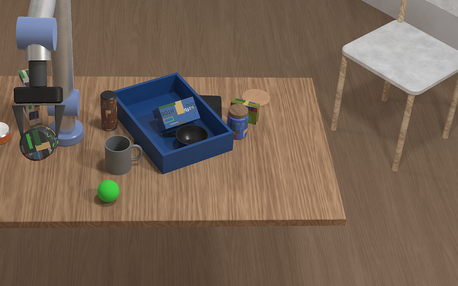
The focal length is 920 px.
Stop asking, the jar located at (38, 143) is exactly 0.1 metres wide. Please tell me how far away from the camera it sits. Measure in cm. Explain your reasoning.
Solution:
Actual size = 10.0 cm (your figure)
Endpoints: (21, 151), (55, 135)
Size in pixels = √((55 - 21)² + (151 - 135)²) = 38 px
Depth = focal length × actual size / size in pixels = 920 × 10.0 / 38 = 242.1 cm
